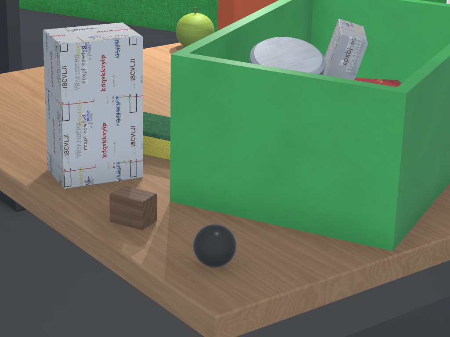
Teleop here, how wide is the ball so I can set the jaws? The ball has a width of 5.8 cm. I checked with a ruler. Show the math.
True size: about 5.8 cm (from the question)
There's nothing to calculate: the width is 5.8 cm.
